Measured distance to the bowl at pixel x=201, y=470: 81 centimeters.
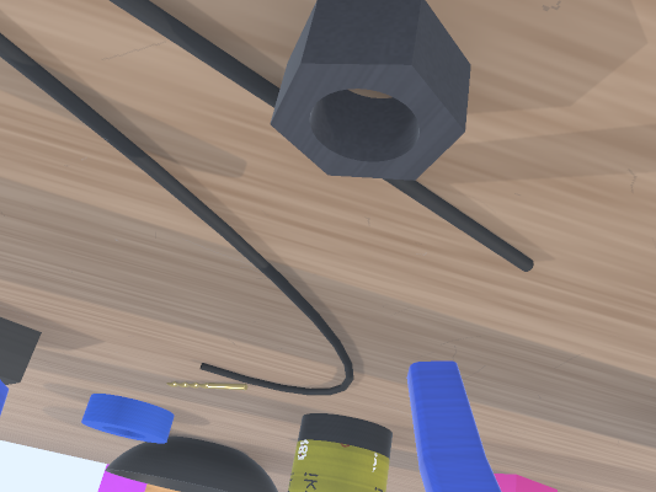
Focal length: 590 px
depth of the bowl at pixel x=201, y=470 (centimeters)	81
